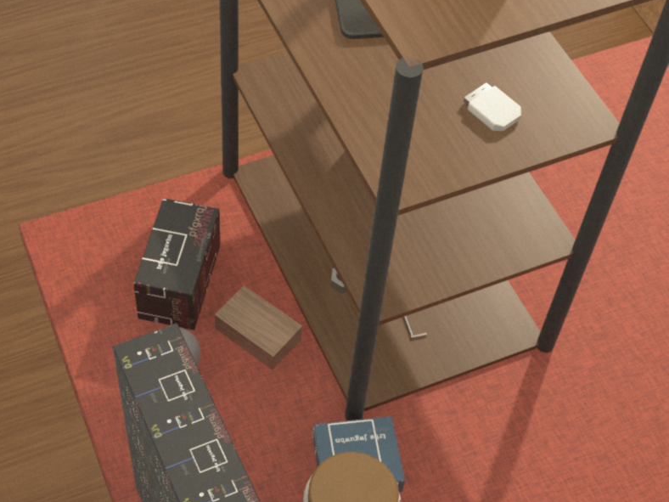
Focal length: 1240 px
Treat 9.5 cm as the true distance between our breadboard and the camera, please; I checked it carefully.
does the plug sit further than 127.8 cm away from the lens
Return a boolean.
False
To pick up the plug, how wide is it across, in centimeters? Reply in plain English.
Probably around 4.4 cm.
